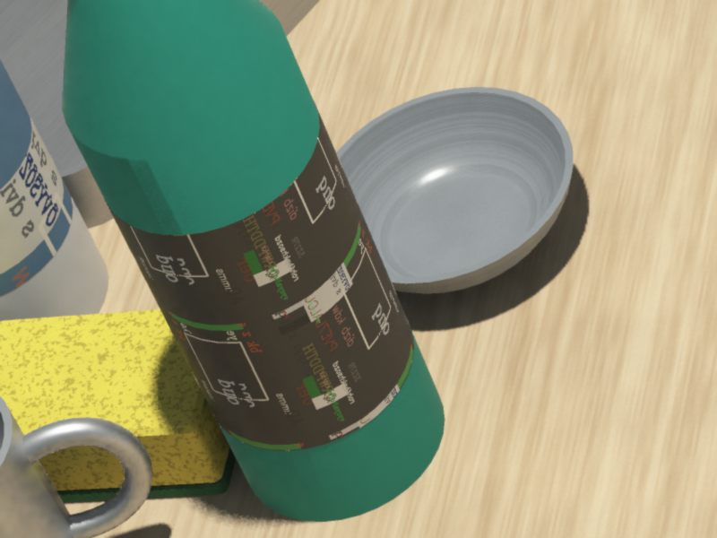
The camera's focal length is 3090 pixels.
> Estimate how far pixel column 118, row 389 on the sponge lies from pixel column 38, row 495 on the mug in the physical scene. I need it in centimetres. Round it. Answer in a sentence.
Measured in 3D, the distance from pixel column 38, row 495 on the mug to pixel column 118, row 389 on the sponge is 6 cm.
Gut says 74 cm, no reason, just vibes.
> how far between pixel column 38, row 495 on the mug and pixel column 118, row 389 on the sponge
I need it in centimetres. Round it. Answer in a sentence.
A straight line from pixel column 38, row 495 on the mug to pixel column 118, row 389 on the sponge would be 6 cm long.
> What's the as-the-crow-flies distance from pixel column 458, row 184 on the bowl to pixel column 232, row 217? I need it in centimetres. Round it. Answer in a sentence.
The vector from pixel column 458, row 184 on the bowl to pixel column 232, row 217 has a length of 21 cm.
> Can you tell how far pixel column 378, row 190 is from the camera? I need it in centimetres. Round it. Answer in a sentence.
The camera sees pixel column 378, row 190 at a depth of 119 cm.
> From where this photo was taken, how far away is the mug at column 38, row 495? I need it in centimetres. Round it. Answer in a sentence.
The depth of the mug at column 38, row 495 is 107 cm.
